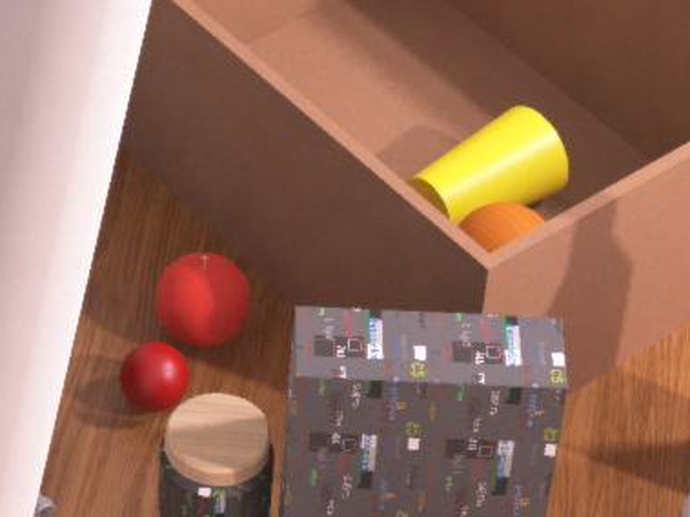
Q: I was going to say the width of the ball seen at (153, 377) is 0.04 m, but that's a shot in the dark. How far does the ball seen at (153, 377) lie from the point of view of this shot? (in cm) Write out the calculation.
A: True span ~ 4.4 cm
Endpoints: (119, 376), (188, 376)
Span in the image = 188 - 119 = 69 px
Focal length ~ 2940 px
Depth = focal length * true span / span in the image = 2940 * 4.4 / 69 = 187.5 cm
